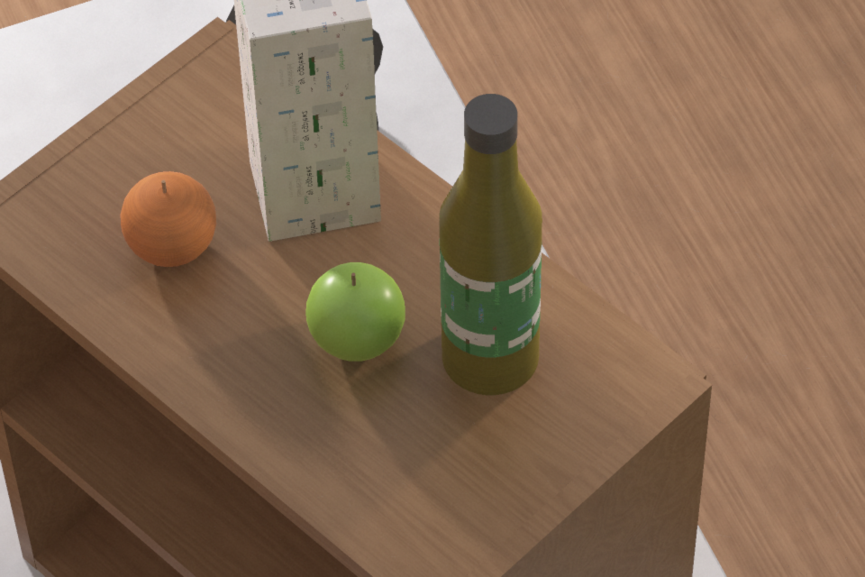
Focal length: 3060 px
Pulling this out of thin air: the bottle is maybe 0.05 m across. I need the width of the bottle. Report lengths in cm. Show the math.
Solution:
Distance from the camera ≈ 177.1 cm
Edge pixels: (440, 244), (541, 244)
Size in the image = 541 - 440 = 101 px
Physical size = distance from the camera * size in the image / focal length = 177.1 * 101 / 3060 = 5.8 cm
